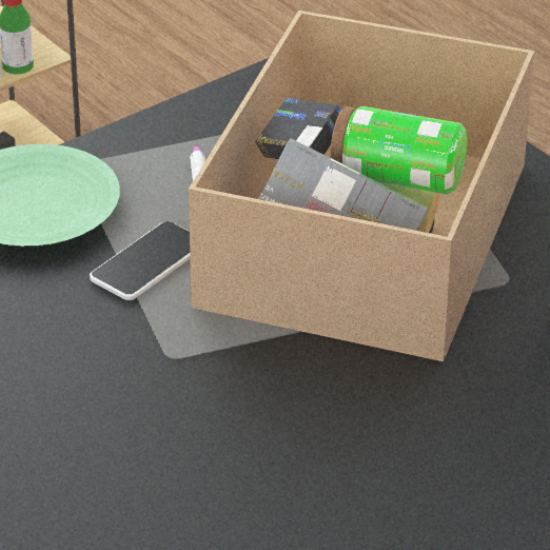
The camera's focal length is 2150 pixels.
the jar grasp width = 0.08 m
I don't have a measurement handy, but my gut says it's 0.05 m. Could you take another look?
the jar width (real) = 0.08 m
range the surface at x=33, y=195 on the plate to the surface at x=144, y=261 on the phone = 0.2 m
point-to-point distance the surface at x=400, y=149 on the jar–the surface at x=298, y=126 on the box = 0.14 m
